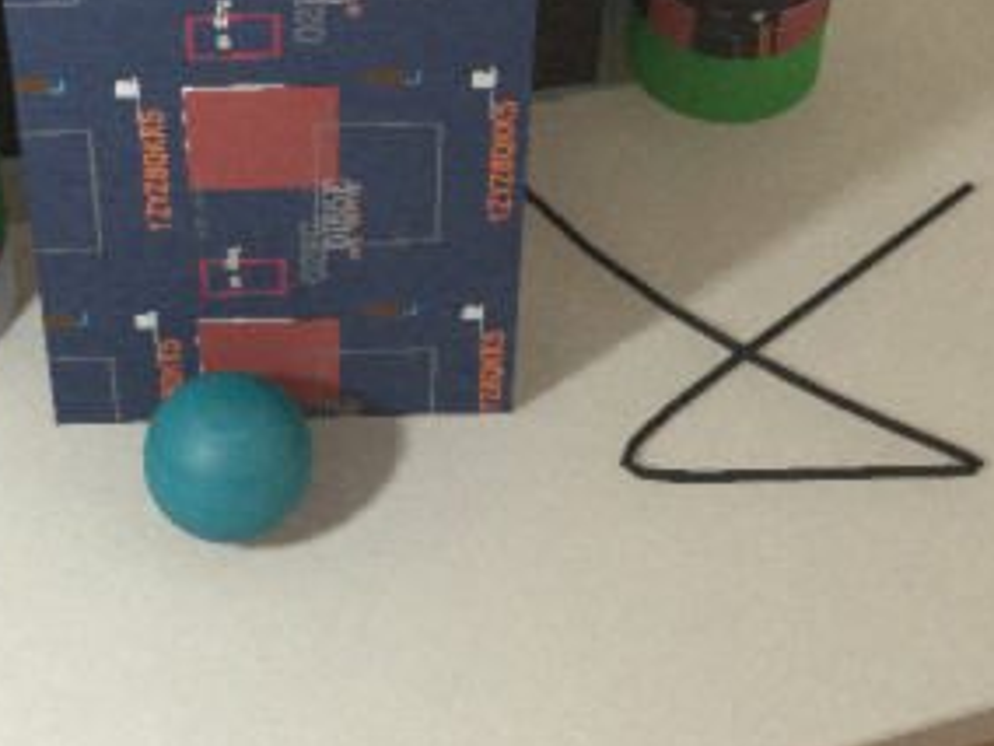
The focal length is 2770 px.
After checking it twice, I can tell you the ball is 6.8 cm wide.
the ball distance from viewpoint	111.1 cm.
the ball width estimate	6.8 cm.
